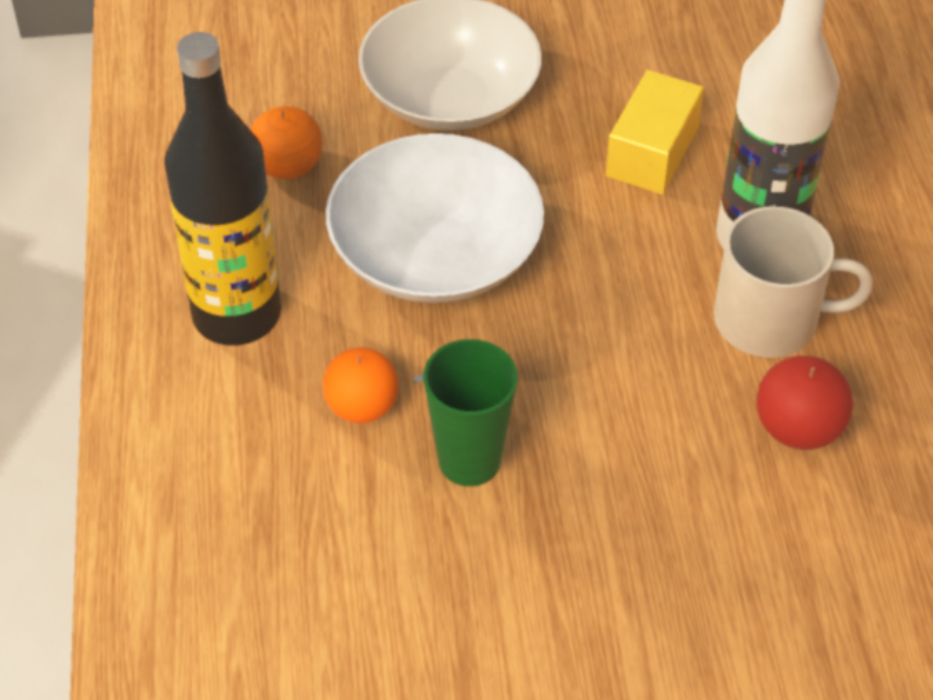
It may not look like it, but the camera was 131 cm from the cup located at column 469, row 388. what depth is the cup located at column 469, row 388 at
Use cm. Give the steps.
Distance from the camera ≈ 131.0 cm (your figure)
Answer: 131.0 cm
